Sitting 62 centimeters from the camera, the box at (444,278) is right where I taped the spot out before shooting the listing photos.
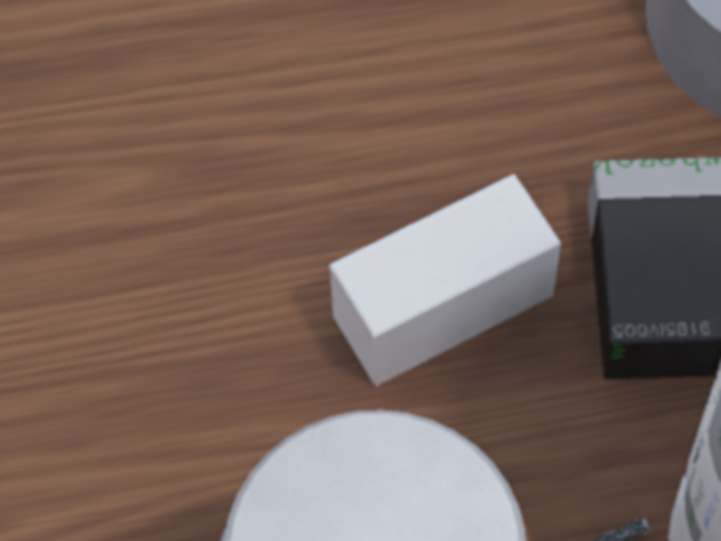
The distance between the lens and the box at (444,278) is 62 centimeters.
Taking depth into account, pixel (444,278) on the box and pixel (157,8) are 16.7 centimeters apart.
